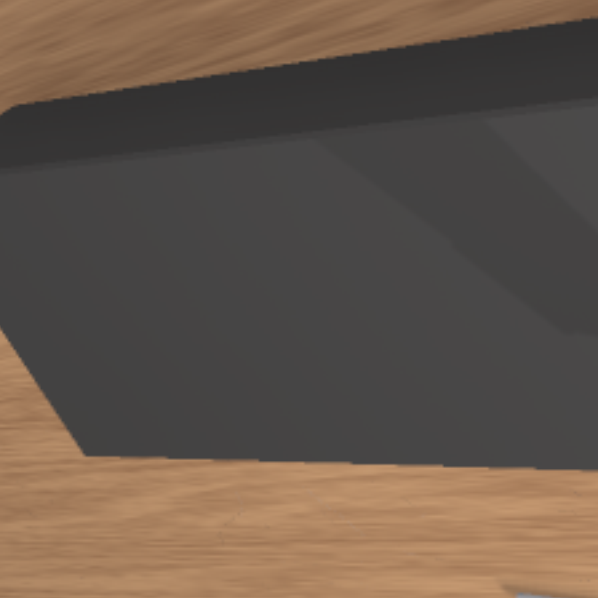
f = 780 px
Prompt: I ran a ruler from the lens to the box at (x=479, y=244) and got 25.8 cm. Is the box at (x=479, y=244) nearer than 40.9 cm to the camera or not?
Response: yes

